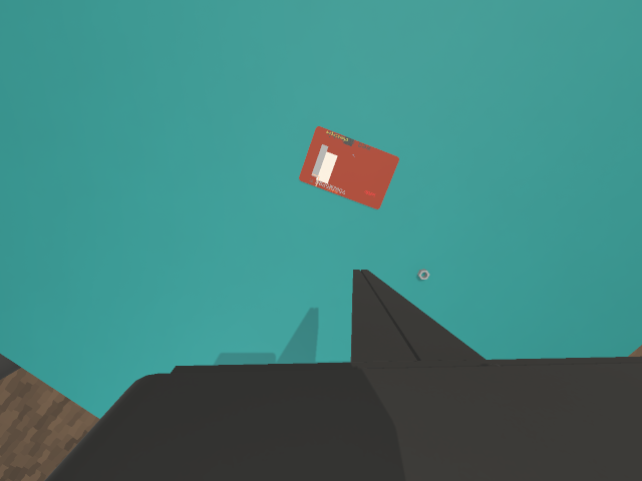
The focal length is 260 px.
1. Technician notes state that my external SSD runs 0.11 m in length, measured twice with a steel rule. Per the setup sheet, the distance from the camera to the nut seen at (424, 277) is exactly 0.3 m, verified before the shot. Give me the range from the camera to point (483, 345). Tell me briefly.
That's 0.32 m.
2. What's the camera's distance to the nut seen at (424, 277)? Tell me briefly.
That's 0.3 m.
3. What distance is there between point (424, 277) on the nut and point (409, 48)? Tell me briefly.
It comes to 0.242 m.
